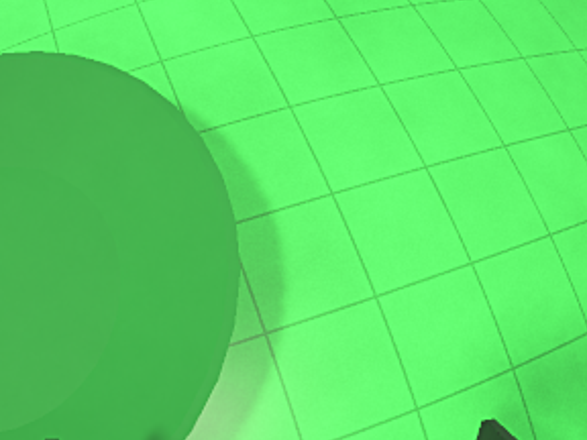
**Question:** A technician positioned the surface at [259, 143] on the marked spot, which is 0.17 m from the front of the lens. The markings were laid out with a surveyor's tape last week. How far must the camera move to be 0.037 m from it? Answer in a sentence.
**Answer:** That would be 0.133 m.

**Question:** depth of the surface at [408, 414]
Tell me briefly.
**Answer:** 0.141 m.

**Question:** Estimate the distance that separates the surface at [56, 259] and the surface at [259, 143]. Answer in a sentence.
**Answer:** I get 0.072 m.

